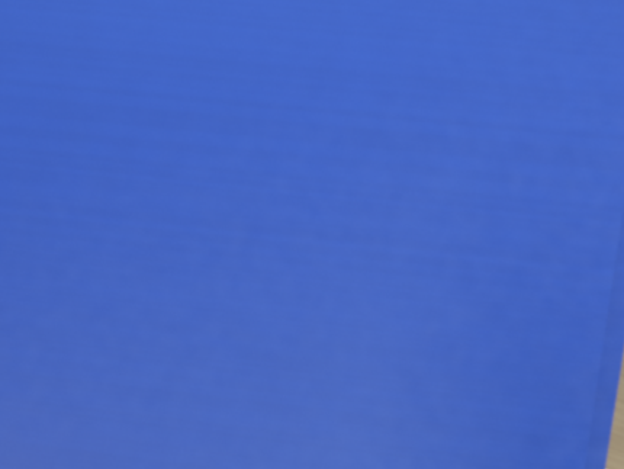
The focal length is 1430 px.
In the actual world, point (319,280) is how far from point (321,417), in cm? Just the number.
6.3
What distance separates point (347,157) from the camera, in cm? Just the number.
50.1
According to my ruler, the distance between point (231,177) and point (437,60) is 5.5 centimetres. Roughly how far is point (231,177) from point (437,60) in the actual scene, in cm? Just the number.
5.5
